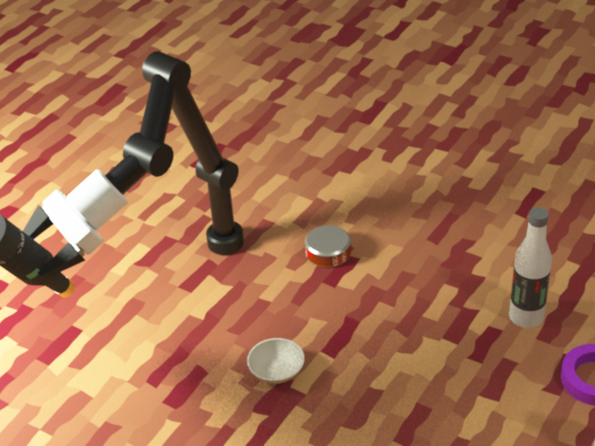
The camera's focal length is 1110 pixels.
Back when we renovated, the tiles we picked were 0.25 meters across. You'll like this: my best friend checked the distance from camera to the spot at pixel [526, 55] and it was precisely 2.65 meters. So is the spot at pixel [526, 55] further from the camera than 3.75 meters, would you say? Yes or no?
no
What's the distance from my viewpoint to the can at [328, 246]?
The camera is 2.11 meters from the can at [328, 246].
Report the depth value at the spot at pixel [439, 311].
It's 2.01 meters away.
